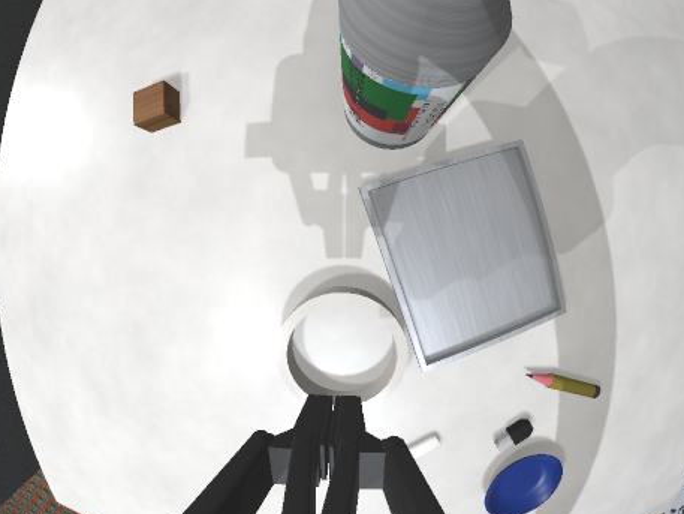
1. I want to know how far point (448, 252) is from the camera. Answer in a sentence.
It's roughly 9.3in from the lens.
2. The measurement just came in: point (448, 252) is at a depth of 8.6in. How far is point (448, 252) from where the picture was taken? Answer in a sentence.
The camera is 8.6in from point (448, 252).
